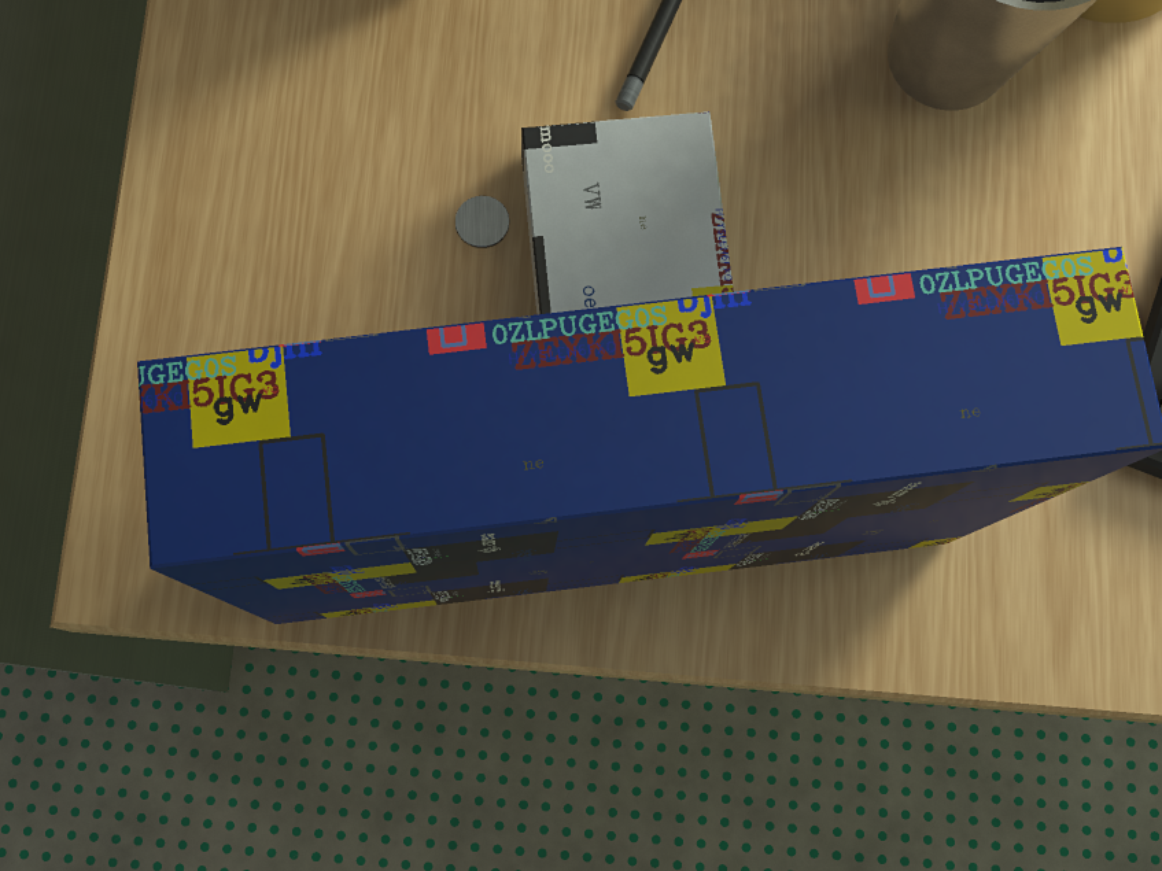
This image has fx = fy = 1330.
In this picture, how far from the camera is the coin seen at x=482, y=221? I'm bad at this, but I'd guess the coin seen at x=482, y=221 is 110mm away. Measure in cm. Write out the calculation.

True size ≈ 2.1 cm
Endpoints: (456, 222), (508, 222)
Size in the image = 508 - 456 = 52 px
Distance = focal length · true size / size in the image = 1330 · 2.1 / 52 = 53.7 cm
